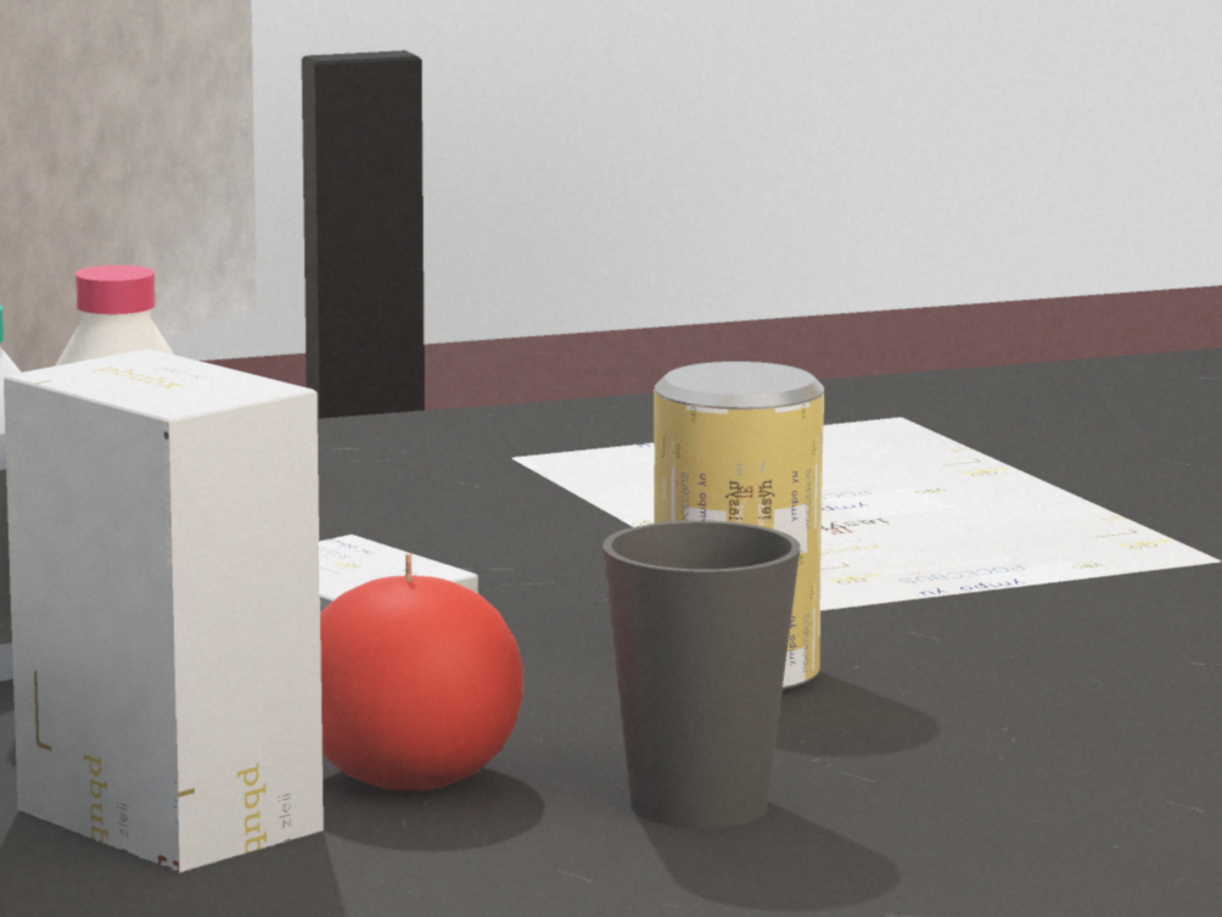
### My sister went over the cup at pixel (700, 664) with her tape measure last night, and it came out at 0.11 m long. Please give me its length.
0.11 m.

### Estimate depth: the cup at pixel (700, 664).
Depth: 1.47 m.

